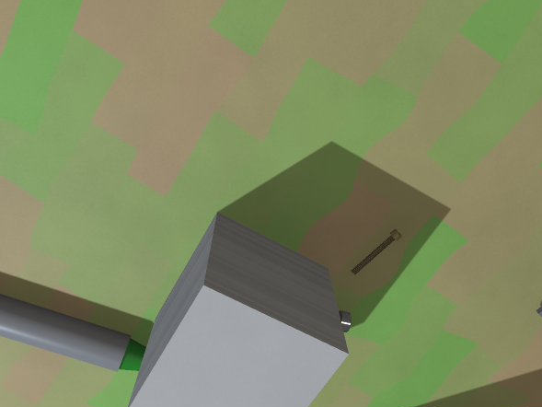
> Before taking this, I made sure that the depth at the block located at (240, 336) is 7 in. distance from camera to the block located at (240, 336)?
7 in
